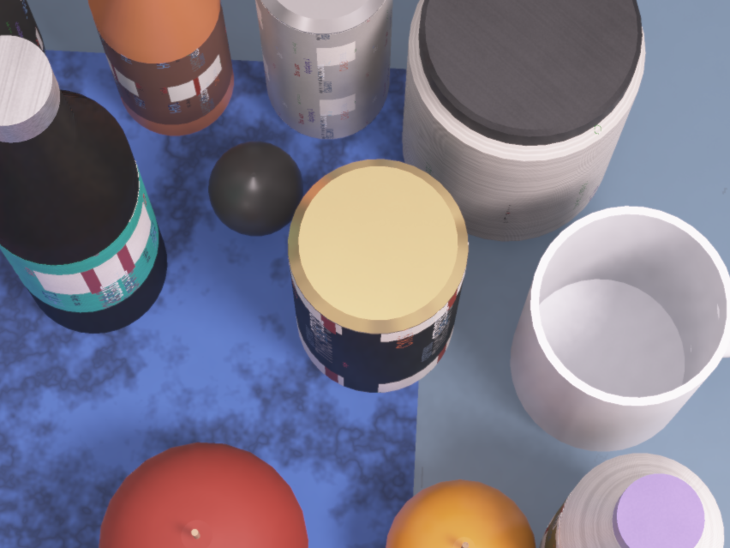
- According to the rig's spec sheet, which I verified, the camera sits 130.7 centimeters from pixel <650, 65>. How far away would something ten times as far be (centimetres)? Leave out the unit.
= 1307
